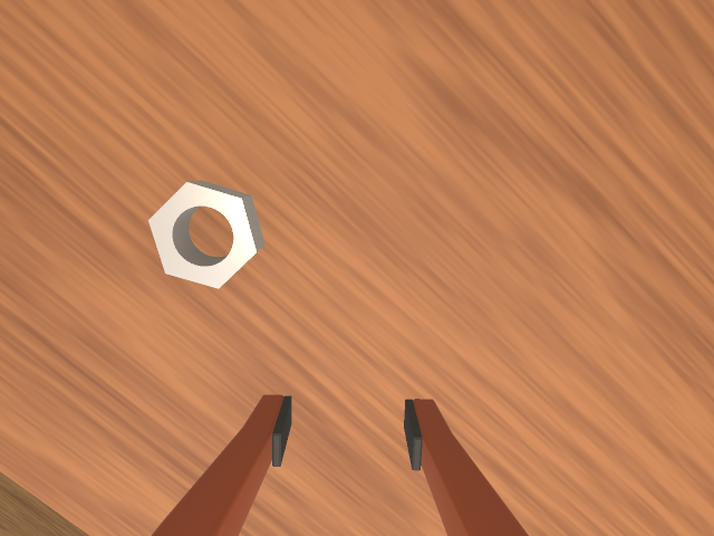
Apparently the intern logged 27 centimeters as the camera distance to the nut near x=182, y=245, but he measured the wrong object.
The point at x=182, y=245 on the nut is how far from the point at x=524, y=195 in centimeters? 14.9 centimeters
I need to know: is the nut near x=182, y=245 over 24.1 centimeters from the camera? nope
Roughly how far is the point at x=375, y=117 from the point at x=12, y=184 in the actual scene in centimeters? 15.9 centimeters
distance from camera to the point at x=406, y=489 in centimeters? 24.3 centimeters
